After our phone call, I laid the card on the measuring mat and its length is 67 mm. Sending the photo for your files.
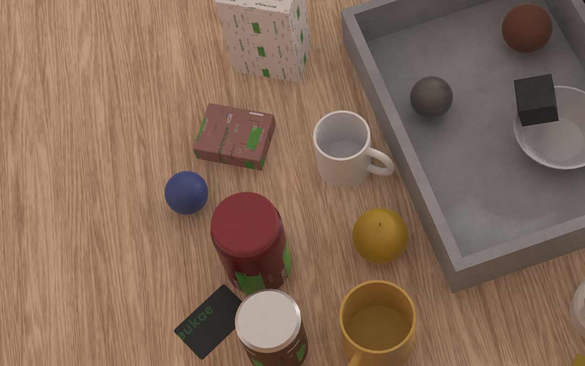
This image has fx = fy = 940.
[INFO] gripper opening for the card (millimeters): 42
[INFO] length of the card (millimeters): 67
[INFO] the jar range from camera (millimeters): 832
